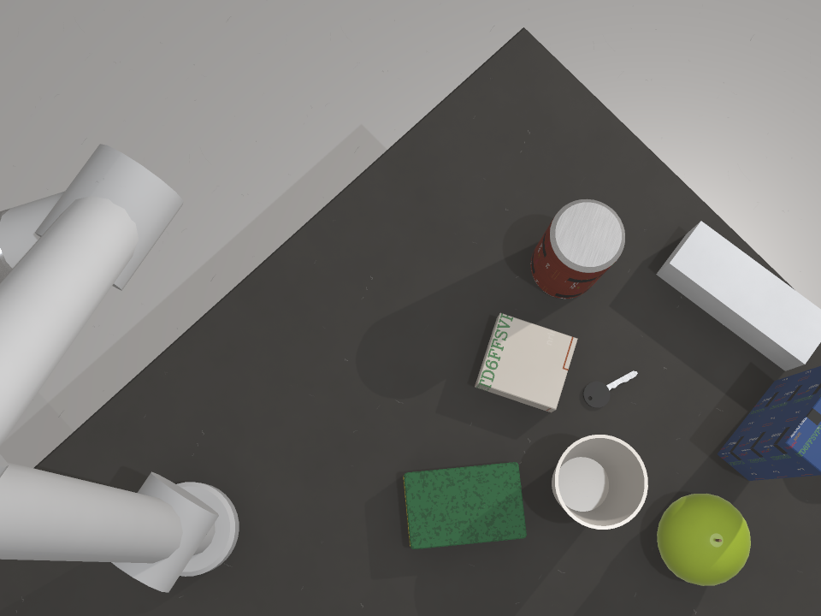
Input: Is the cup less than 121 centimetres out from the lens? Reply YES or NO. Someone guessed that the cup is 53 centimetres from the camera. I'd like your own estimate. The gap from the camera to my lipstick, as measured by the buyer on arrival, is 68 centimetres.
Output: YES.
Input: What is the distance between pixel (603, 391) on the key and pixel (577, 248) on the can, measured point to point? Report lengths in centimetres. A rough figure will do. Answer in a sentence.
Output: A string stretched from pixel (603, 391) on the key to pixel (577, 248) on the can would measure 17 centimetres.
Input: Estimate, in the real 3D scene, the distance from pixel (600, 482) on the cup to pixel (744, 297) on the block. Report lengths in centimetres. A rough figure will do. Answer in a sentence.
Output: The 3D distance between pixel (600, 482) on the cup and pixel (744, 297) on the block comes to 22 centimetres.
